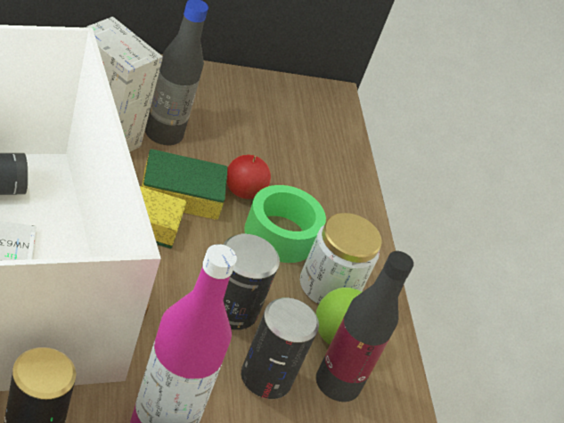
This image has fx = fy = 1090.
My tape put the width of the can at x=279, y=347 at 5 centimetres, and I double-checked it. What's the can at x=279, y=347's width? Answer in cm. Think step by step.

True span = 5.0 cm (your figure)
So the width is 5.0 cm.
